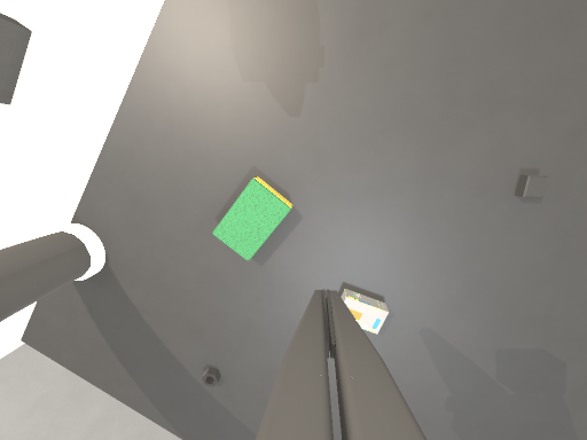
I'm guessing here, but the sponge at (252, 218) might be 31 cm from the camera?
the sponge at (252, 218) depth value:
33.4 cm
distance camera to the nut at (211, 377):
44.4 cm
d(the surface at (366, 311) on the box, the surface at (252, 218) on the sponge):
20.2 cm
